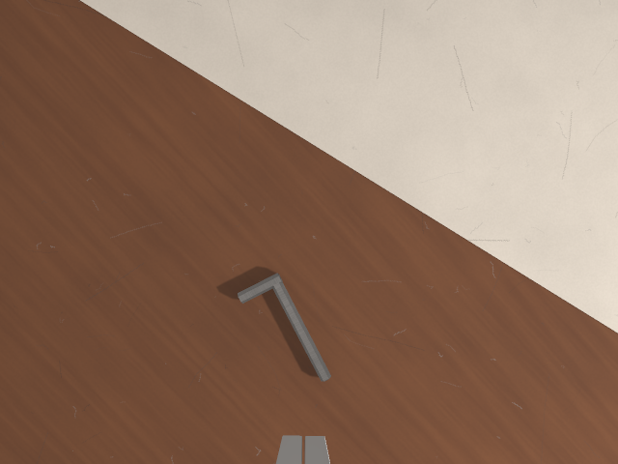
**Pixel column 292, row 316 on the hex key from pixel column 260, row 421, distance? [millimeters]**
roughly 47 mm

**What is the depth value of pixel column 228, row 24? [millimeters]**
roughly 233 mm

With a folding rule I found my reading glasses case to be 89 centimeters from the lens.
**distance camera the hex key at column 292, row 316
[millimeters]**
roughly 239 mm

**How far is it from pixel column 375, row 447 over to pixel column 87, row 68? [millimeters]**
roughly 190 mm

